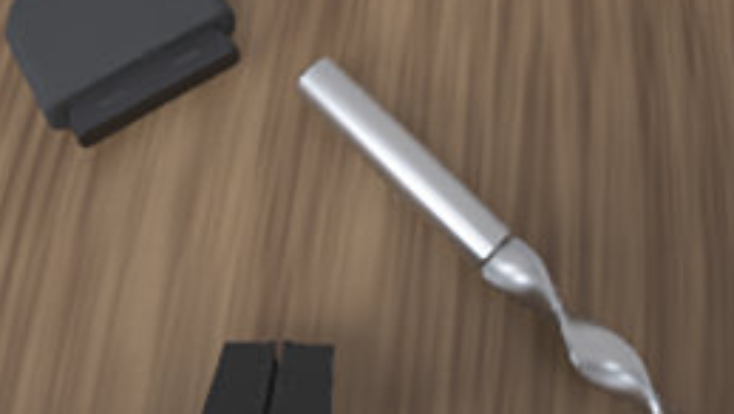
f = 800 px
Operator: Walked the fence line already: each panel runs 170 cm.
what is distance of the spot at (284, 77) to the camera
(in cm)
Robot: 15.5 cm
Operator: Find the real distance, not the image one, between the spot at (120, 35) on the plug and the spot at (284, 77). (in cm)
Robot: 3.3 cm
